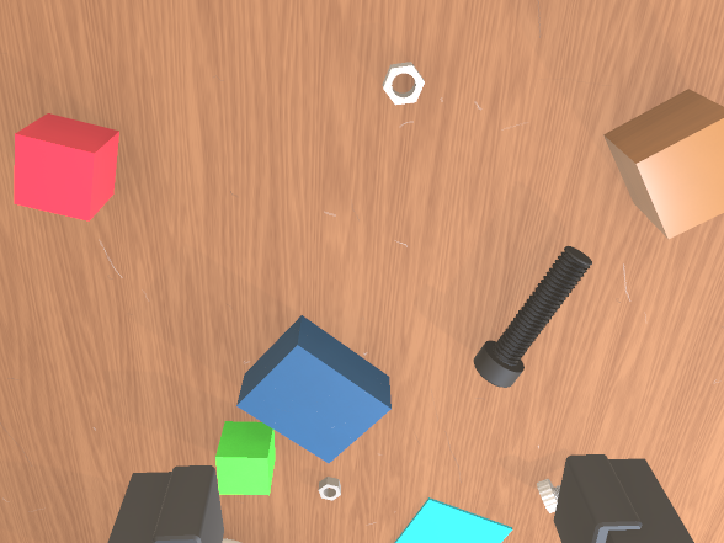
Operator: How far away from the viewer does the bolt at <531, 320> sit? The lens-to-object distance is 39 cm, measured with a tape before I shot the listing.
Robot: 39 cm
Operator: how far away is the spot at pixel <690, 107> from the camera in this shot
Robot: 32.8 cm
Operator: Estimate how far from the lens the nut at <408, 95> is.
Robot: 33.8 cm
